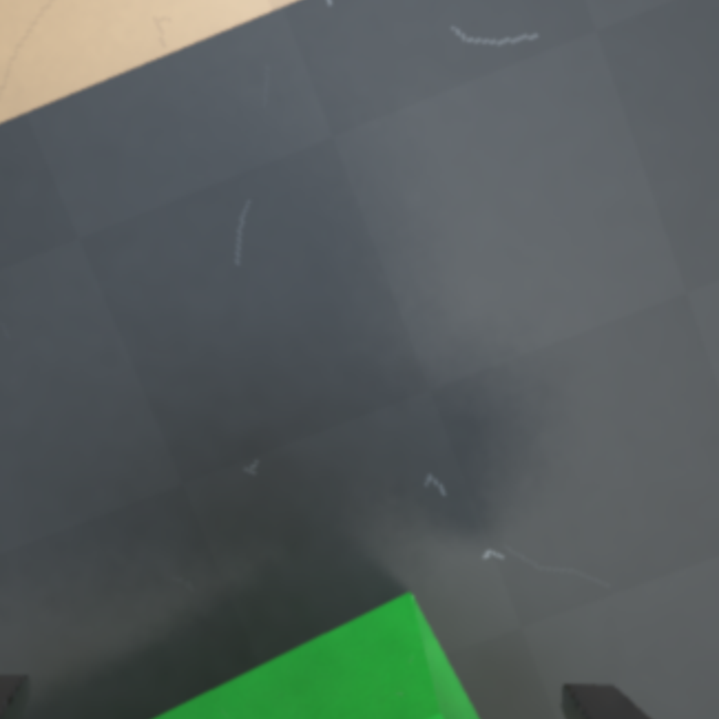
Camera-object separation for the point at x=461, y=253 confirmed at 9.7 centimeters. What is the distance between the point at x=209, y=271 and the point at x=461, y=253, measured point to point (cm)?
about 3.2 centimeters

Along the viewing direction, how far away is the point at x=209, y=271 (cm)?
about 9.6 centimeters

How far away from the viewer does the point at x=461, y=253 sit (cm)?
9.7 centimeters

